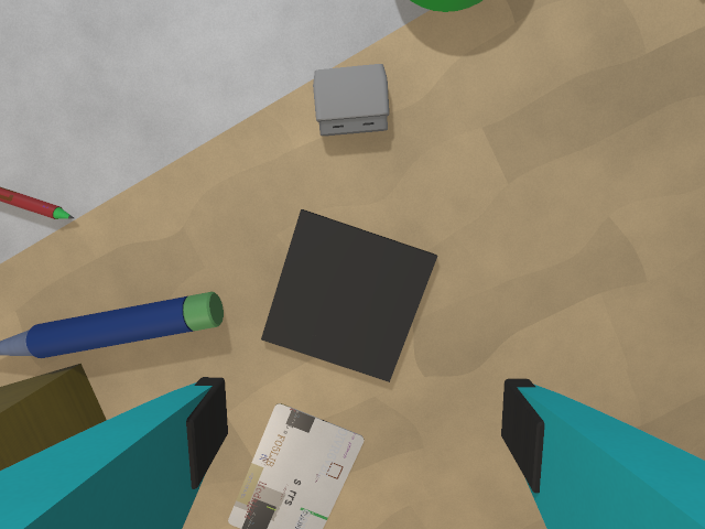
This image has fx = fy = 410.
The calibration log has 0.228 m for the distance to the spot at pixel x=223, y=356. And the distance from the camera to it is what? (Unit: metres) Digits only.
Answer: 0.228
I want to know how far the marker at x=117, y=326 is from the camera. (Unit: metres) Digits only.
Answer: 0.208
